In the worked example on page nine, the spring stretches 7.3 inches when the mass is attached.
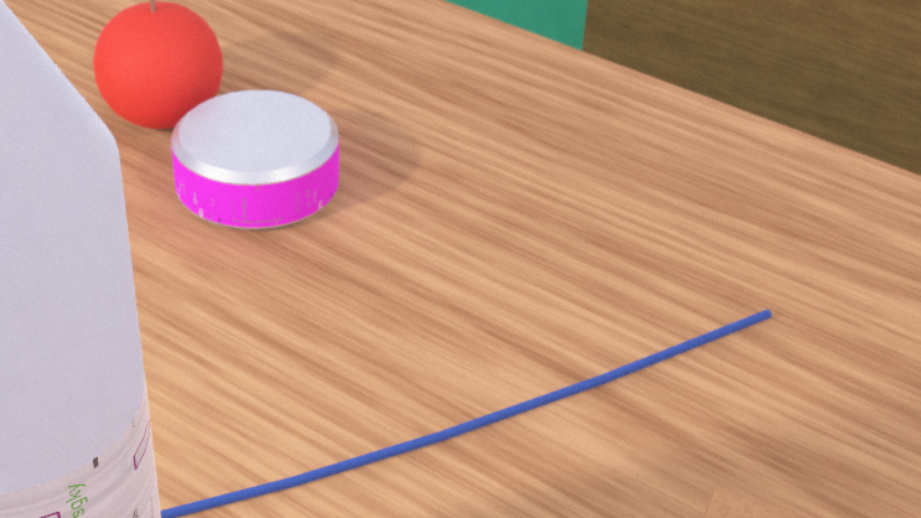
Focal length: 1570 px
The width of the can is 3.3 inches.
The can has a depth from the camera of 30.4 inches.
